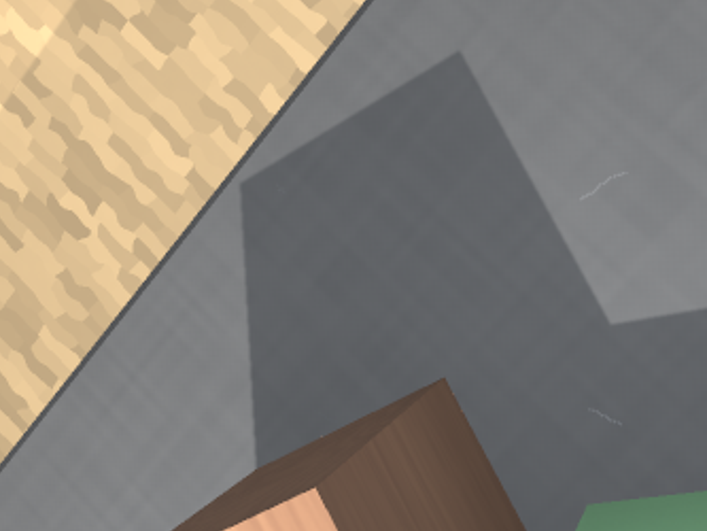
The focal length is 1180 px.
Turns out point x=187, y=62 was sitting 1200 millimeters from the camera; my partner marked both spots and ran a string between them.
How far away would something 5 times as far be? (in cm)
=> 600
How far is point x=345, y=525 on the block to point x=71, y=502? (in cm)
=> 11.1
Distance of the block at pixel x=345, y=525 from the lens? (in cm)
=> 16.2
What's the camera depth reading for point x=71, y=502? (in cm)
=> 25.5
